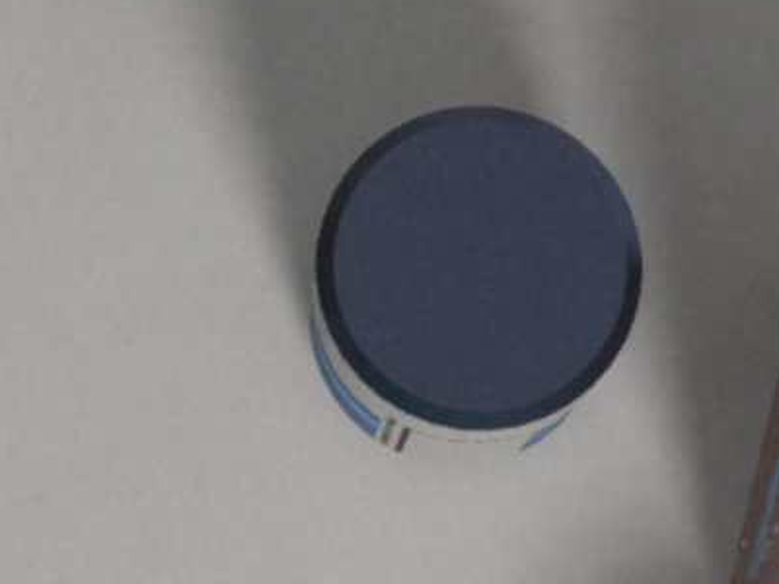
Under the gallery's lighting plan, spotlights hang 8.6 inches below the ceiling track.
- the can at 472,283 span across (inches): 2.9
